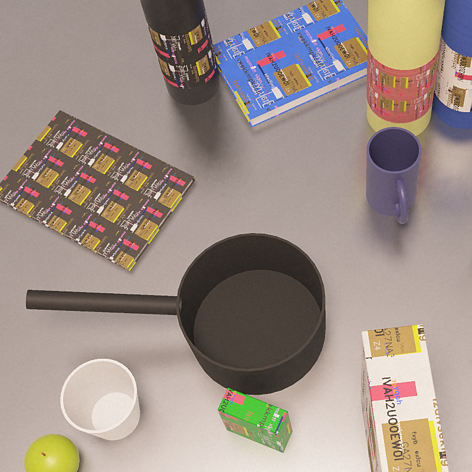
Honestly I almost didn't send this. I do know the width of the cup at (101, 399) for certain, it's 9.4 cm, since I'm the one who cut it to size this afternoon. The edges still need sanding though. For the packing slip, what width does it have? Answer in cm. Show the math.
Real span = 9.4 cm (as stated)
So the width is 9.4 cm.
